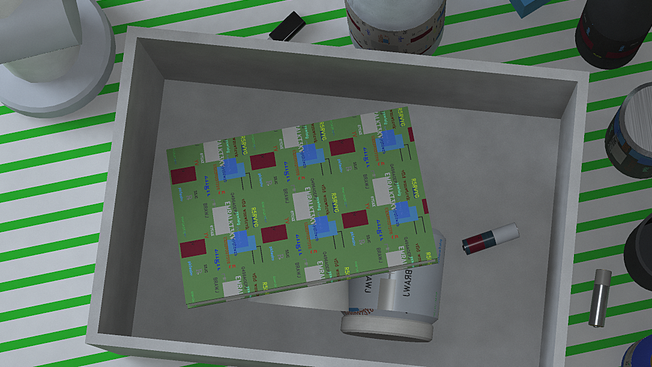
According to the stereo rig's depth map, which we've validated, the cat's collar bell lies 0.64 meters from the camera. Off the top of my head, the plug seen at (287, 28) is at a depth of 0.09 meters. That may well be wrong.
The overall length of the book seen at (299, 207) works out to 0.2 meters.
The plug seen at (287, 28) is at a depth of 1.62 meters.
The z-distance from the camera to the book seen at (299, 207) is 1.45 meters.
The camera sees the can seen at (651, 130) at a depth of 1.49 meters.
